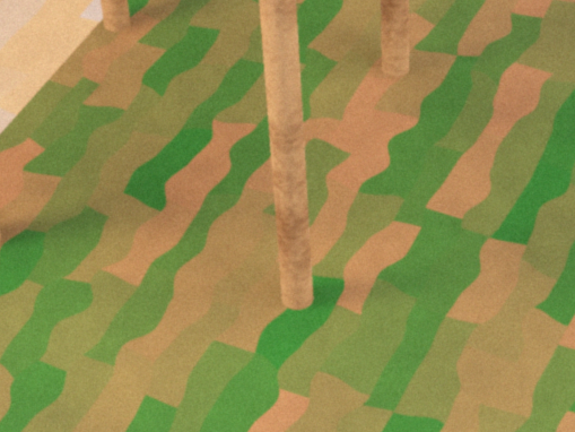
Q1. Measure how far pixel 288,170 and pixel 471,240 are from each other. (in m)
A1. 0.121 metres

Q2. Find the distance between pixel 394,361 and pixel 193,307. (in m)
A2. 0.094 metres

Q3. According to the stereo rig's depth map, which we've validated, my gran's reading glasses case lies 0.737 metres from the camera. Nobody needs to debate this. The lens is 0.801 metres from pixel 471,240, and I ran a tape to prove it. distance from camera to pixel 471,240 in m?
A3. 0.801 metres

